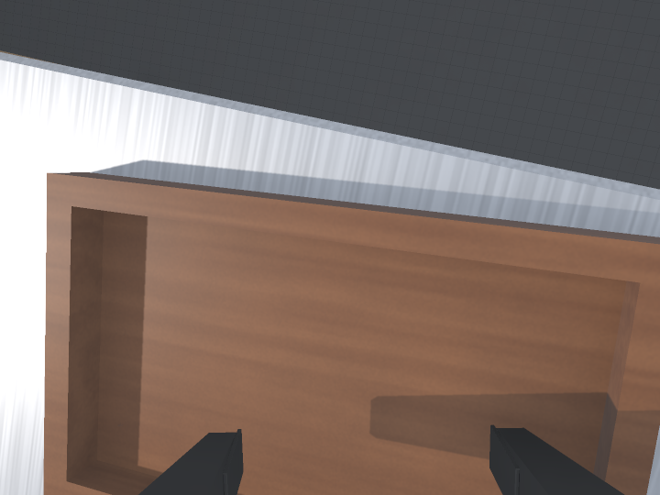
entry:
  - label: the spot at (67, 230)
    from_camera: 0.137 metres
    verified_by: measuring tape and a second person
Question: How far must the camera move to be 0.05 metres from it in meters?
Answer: That comes to 0.087 metres.

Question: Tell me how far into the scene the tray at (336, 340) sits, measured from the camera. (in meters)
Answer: The depth is 0.132 metres.

